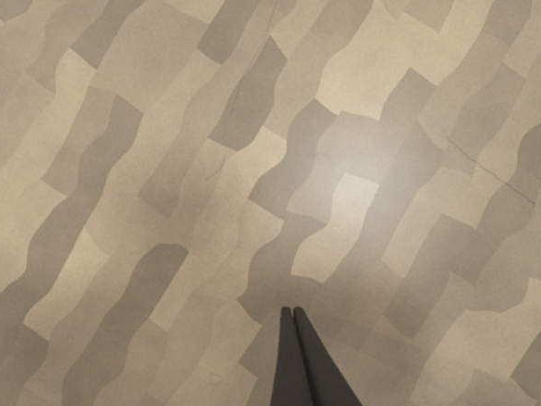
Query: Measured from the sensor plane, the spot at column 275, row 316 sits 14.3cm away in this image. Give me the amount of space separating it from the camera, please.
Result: 14.3cm.
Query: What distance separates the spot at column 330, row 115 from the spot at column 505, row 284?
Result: 9.3cm.
